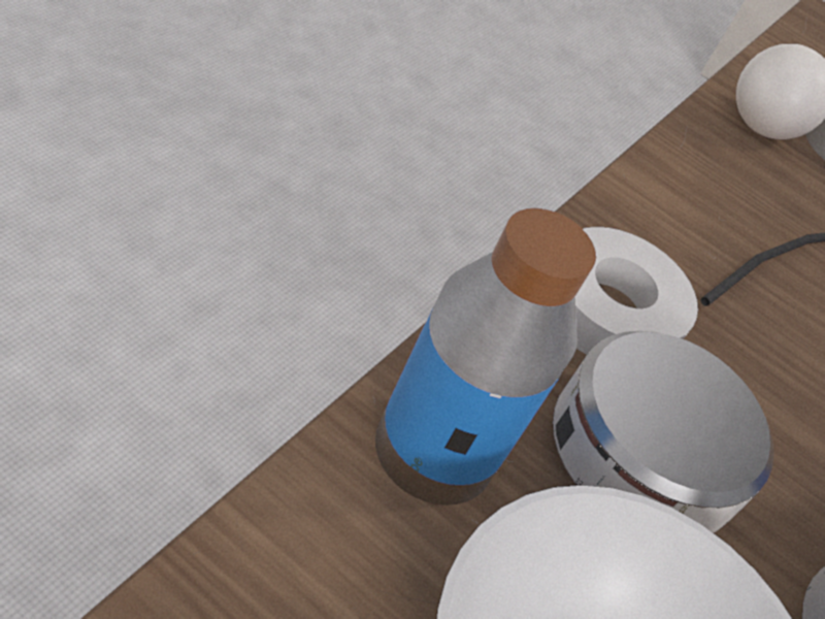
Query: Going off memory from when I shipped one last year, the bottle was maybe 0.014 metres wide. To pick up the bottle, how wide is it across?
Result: Just about 0.047 metres.
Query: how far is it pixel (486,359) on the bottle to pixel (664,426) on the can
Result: Roughly 0.108 metres.
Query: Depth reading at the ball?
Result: Approximately 0.585 metres.
